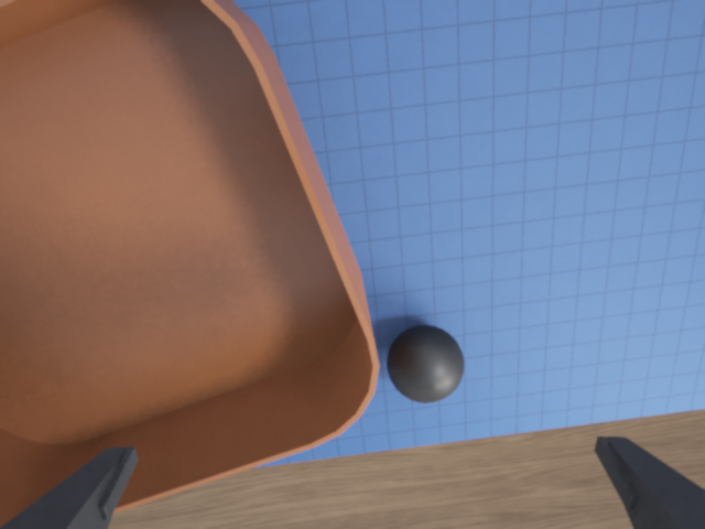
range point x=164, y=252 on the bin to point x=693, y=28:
0.263 m.
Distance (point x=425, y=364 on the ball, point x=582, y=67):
0.153 m.
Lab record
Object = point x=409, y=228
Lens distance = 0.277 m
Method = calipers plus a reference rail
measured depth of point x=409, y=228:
0.277 m.
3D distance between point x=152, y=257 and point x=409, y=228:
0.136 m.
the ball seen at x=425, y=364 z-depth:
0.267 m.
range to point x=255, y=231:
0.268 m.
